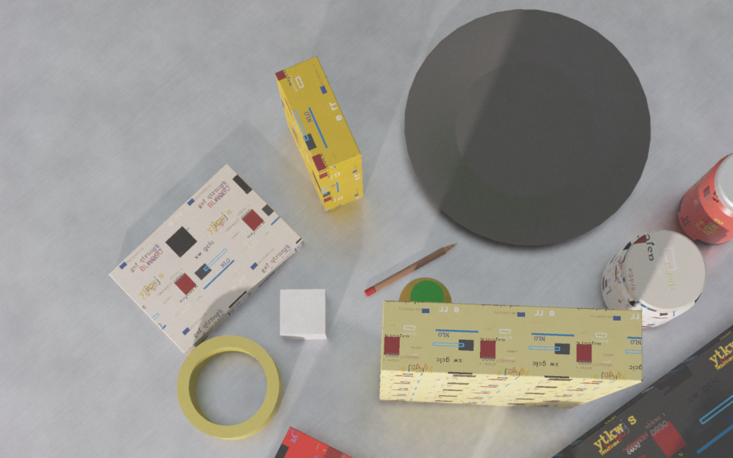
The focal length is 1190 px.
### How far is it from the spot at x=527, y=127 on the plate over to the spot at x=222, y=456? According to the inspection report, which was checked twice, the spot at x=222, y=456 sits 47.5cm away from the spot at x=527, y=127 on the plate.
47.5cm.

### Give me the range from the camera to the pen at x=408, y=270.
About 124.6cm.

